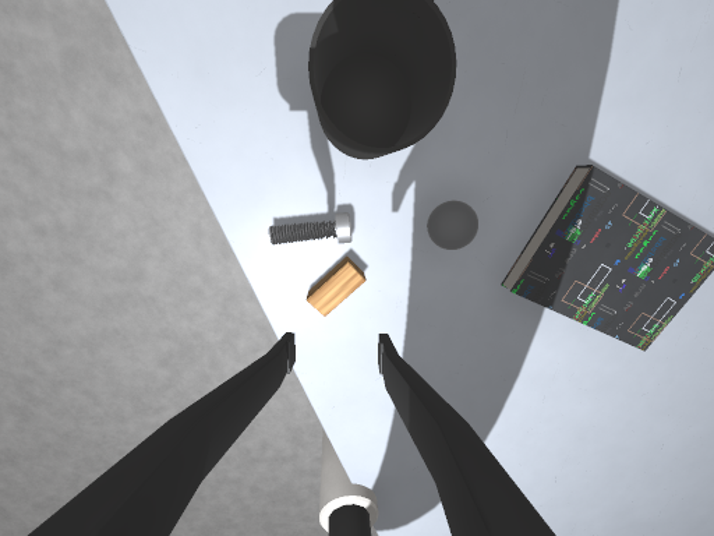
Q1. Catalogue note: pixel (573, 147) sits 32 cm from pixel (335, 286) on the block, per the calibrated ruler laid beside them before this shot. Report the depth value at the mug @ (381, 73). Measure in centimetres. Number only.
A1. 28.5

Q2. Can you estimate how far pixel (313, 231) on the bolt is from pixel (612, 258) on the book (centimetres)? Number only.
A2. 37.1

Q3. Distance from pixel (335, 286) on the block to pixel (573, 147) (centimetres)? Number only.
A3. 32

